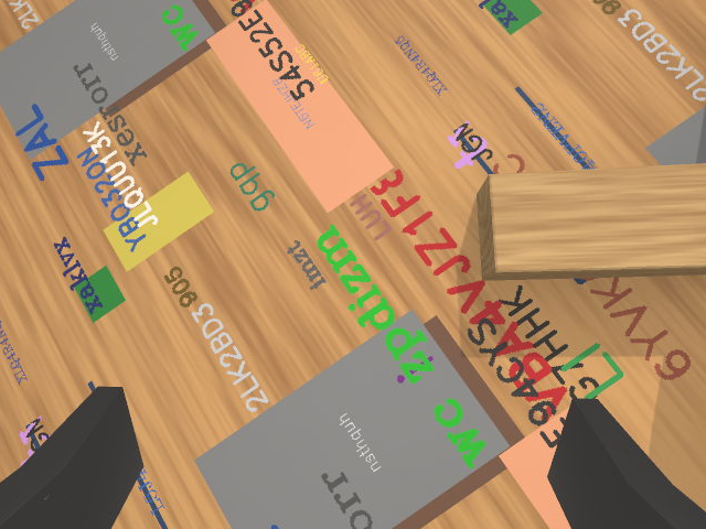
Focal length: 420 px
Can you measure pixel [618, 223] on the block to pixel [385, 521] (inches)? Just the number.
4.8
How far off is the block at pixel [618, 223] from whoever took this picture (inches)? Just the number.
5.1
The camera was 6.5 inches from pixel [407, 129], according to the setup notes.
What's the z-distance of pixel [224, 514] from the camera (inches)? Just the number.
5.8
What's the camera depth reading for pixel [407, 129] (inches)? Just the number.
6.5
